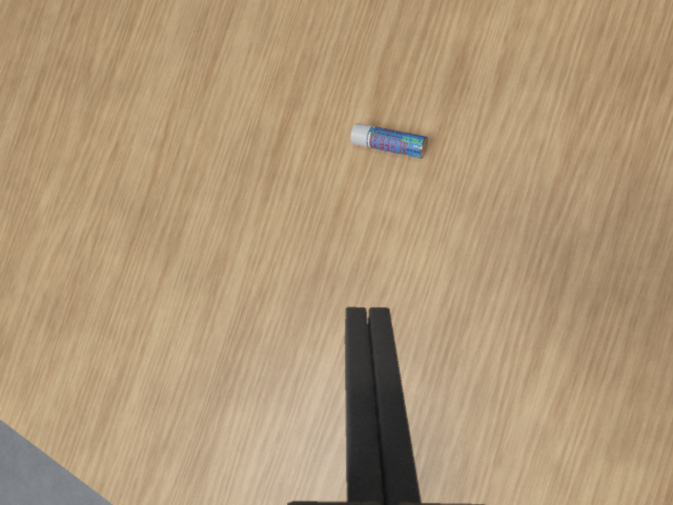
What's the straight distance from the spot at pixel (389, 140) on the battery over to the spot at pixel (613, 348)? approx 7 inches
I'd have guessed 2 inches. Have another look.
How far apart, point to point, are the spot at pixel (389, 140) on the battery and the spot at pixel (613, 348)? I get 7 inches.
